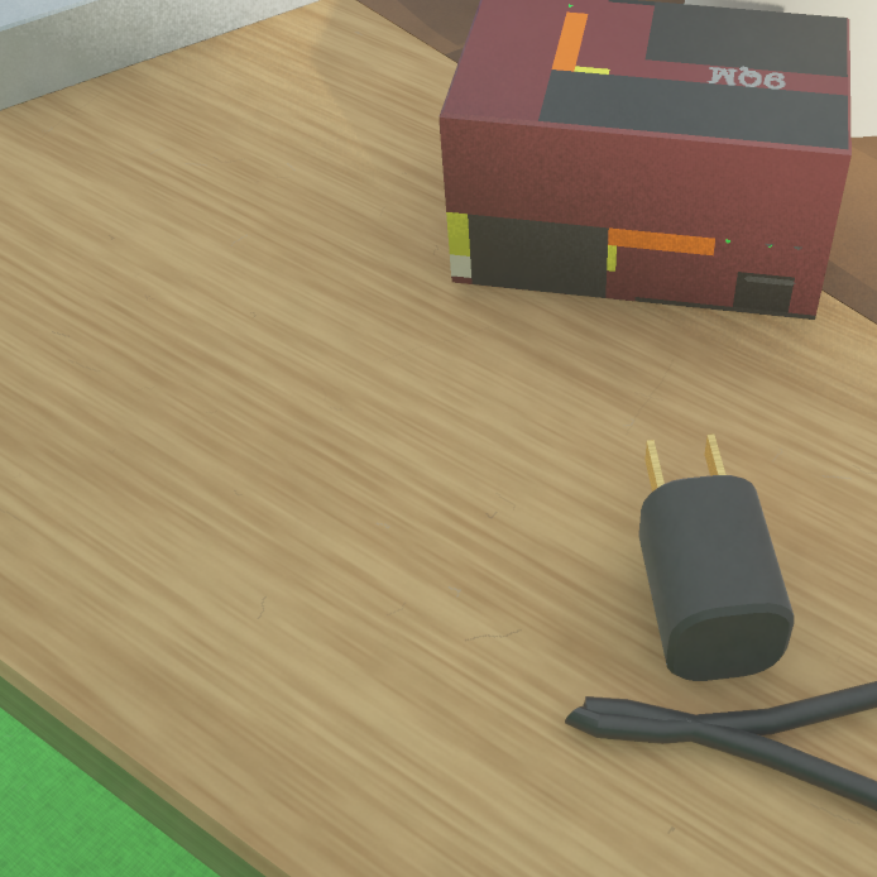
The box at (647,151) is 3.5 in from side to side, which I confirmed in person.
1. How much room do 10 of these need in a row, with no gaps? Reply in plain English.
Going by the figure you gave, it's 35 in.
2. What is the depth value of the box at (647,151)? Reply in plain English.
The box at (647,151) sits 10.7 in from the camera.
